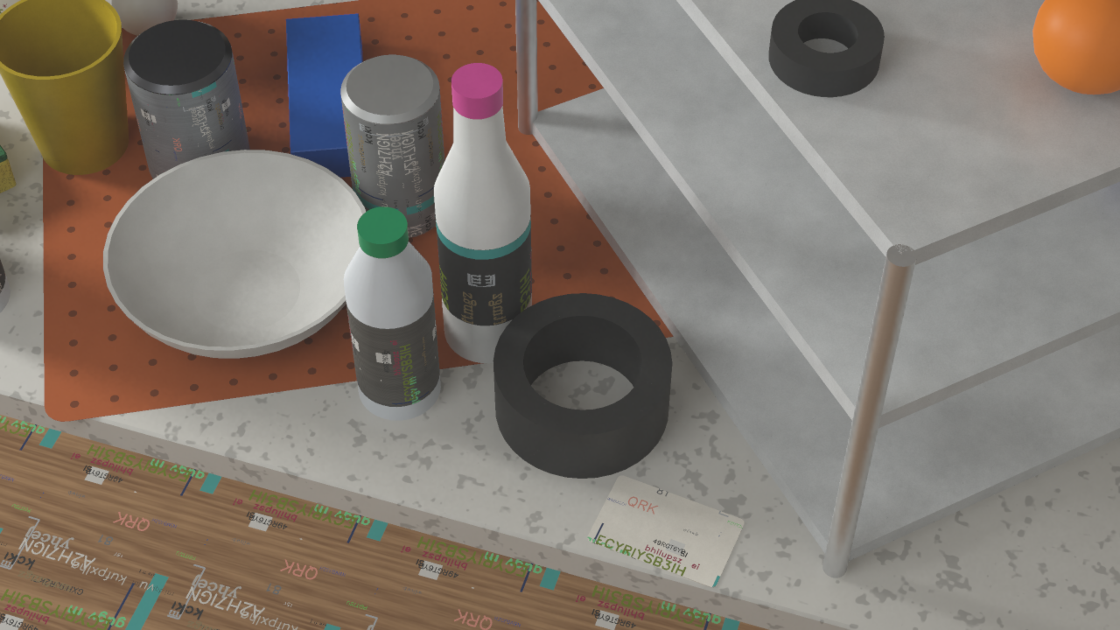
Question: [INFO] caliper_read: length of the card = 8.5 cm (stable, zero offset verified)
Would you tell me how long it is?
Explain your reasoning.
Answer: Real span ≈ 8.5 cm (given)
No estimate is needed, so the answer is 8.5 cm.
